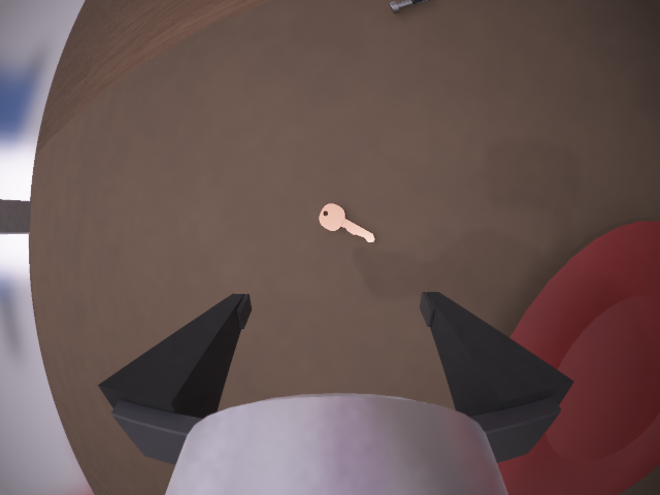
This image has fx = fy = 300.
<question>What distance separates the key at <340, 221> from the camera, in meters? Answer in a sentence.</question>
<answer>The depth of the key at <340, 221> is 0.213m.</answer>
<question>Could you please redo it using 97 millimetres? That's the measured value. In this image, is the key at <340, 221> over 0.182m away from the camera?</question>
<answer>no</answer>
